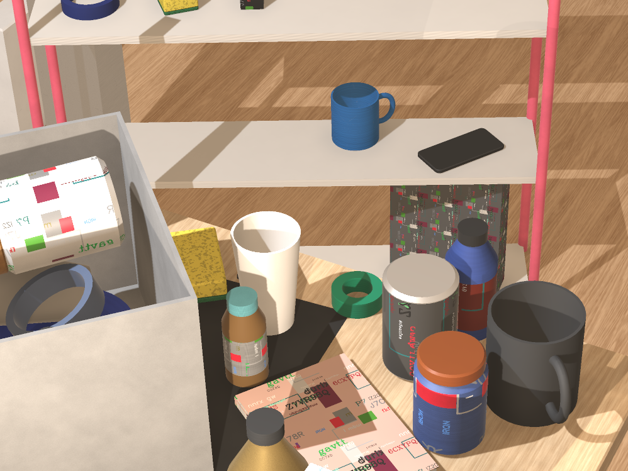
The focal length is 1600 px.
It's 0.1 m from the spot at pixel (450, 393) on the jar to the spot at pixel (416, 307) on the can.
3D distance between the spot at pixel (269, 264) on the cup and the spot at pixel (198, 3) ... 1.21 m
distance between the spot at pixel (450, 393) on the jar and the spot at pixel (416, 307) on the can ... 0.1 m
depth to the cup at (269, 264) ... 1.49 m
